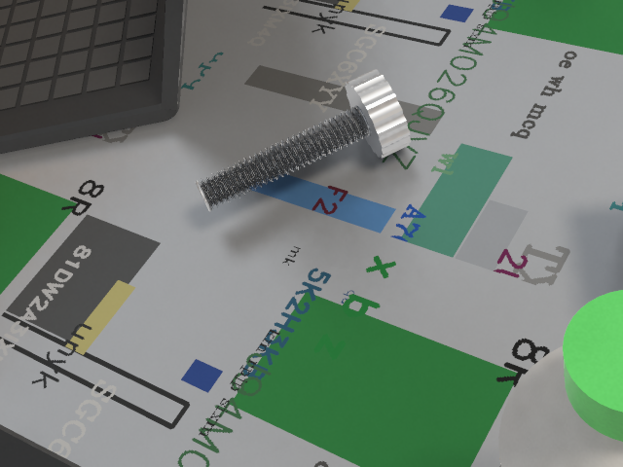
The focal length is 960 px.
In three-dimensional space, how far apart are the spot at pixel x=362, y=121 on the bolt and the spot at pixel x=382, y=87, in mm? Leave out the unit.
19
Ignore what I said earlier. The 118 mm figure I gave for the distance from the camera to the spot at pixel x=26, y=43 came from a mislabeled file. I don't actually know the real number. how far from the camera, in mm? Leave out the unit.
549
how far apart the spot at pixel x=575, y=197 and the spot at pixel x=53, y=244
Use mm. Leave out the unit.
244
